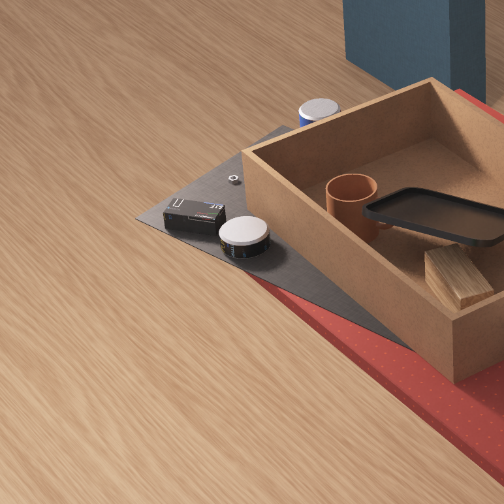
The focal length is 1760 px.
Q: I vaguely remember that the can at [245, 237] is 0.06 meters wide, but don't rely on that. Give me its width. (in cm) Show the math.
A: Distance from the camera ≈ 292.2 cm
Edge pixels: (220, 240), (269, 234)
Size in pixels = √((269 − 220)² + (240 − 234)²) = 49 px
Actual size = distance from the camera × size in pixels ÷ focal length = 292.2 × 49 ÷ 1760 = 8.1 cm
